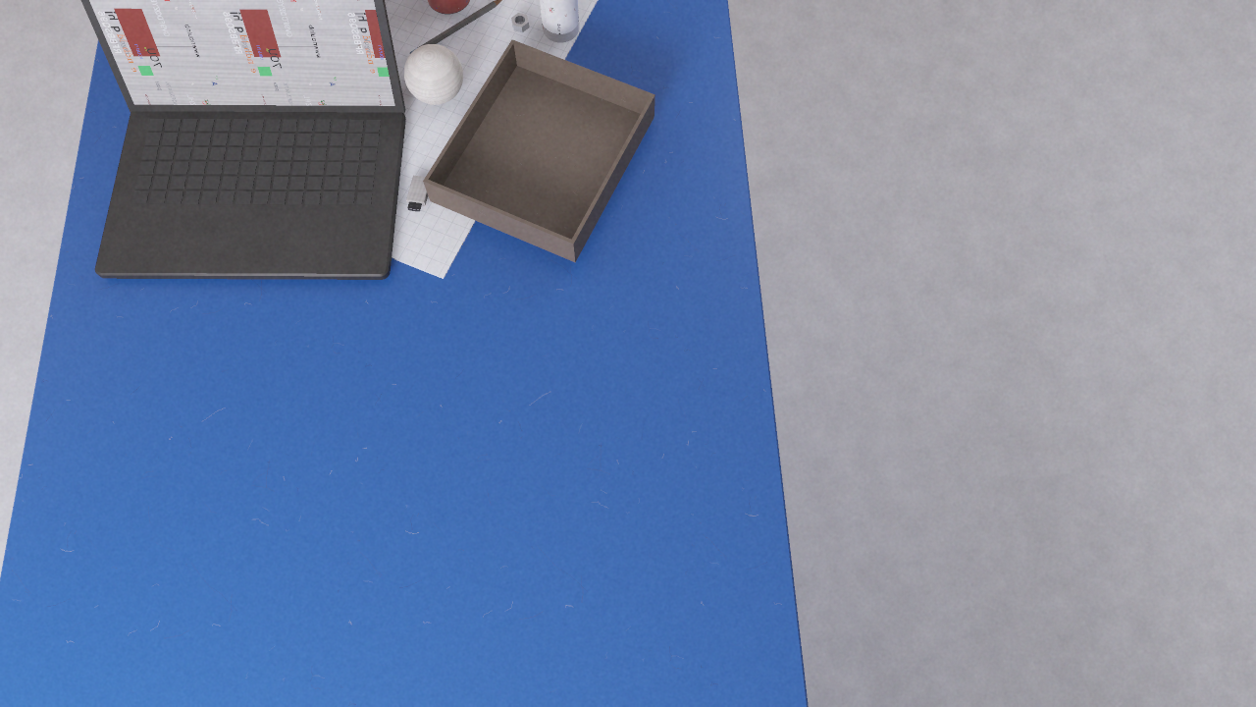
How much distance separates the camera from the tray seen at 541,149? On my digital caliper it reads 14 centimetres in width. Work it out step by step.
Physical size ≈ 14.0 cm (given)
Opposite edges: (469, 108), (616, 187)
Apparent size = √((616 − 469)² + (187 − 108)²) = 167 px
Focal length ≈ 980 px
Distance from the camera = focal length × physical size / apparent size = 980 × 14.0 / 167 = 82.2 cm
